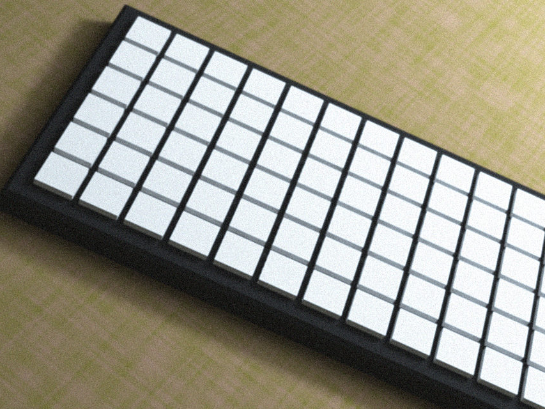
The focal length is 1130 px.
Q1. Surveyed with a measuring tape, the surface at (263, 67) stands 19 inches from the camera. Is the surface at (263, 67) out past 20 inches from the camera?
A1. No.

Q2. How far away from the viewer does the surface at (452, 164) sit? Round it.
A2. Around 19 inches.

